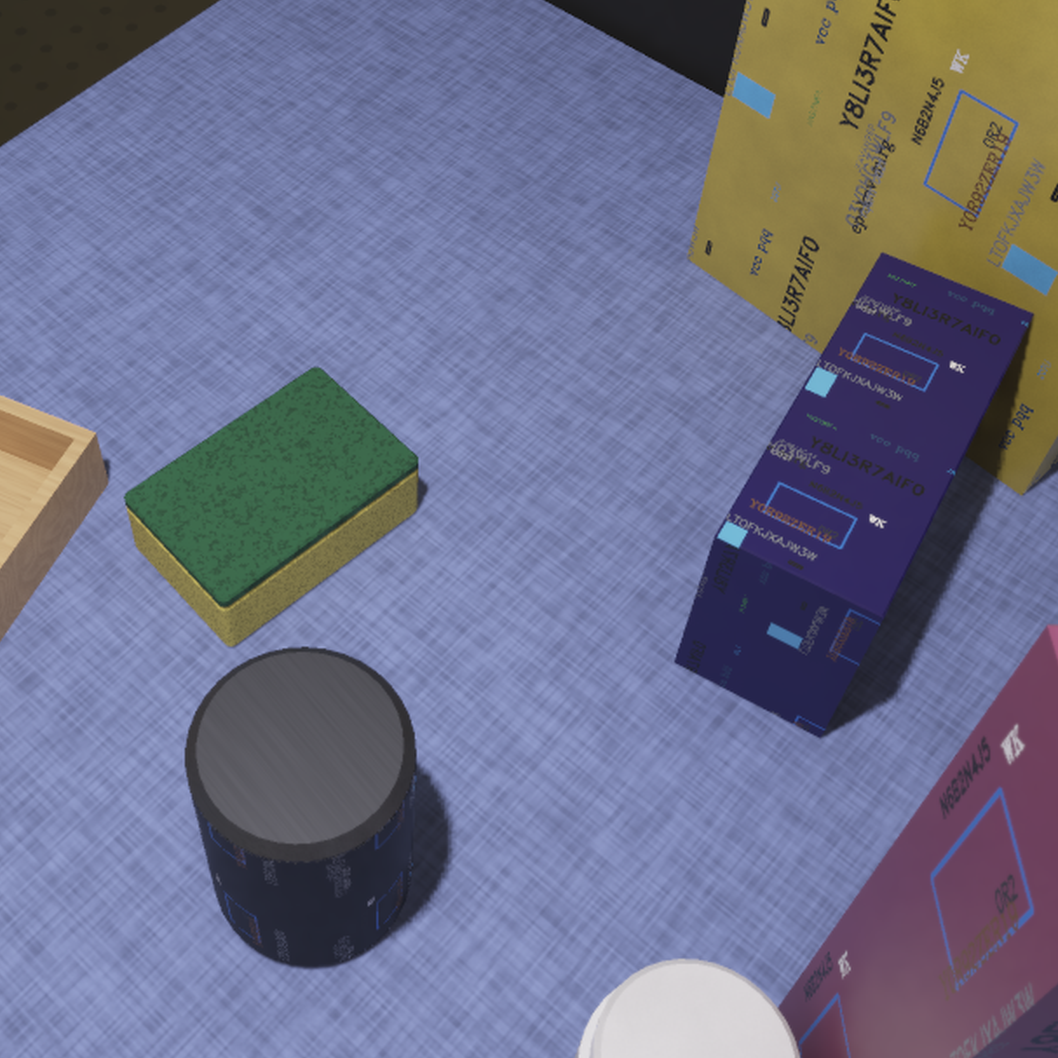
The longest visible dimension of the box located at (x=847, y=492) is 18.6 centimetres.
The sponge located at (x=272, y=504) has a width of 7.5 centimetres.
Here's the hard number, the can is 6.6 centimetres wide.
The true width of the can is 6.6 centimetres.
